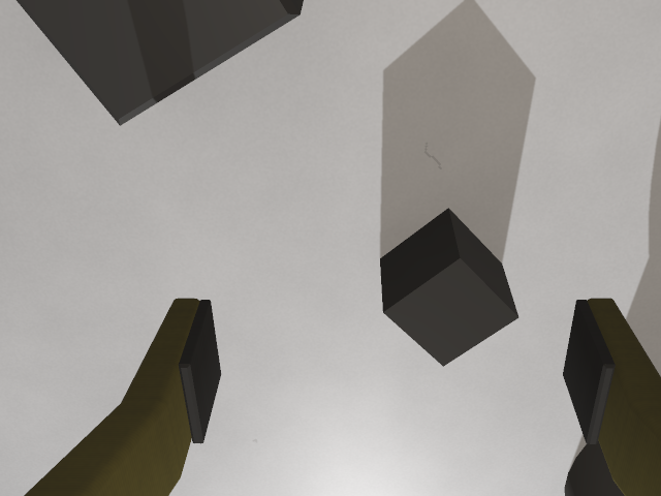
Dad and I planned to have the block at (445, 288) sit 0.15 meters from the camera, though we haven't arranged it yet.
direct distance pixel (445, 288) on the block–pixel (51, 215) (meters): 0.1
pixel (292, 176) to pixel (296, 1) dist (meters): 0.05
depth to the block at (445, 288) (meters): 0.16
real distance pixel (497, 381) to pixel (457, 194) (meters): 0.06
